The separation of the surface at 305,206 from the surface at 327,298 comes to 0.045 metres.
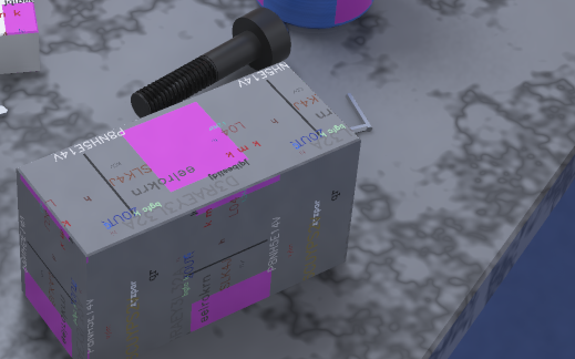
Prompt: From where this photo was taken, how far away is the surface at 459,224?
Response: 0.772 metres

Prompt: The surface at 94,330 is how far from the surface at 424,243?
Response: 0.149 metres

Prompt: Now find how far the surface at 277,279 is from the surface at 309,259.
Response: 0.015 metres

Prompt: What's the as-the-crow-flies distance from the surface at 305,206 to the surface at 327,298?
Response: 0.045 metres

